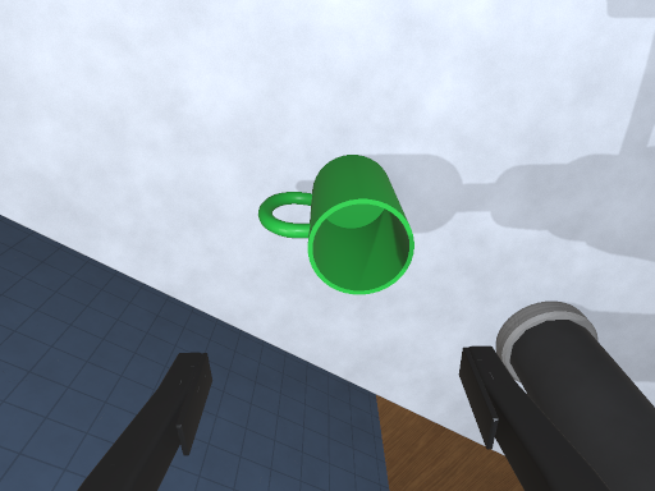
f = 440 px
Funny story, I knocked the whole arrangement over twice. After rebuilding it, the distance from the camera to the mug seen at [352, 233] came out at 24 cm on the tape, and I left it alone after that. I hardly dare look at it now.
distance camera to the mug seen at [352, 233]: 24 cm
